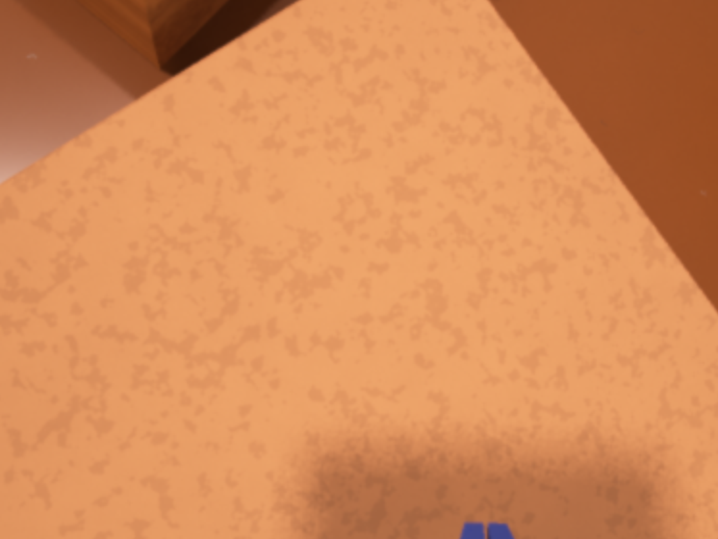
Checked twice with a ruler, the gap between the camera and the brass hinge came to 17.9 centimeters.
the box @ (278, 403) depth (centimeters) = 16.1
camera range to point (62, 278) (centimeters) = 16
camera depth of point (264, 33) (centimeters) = 17.4
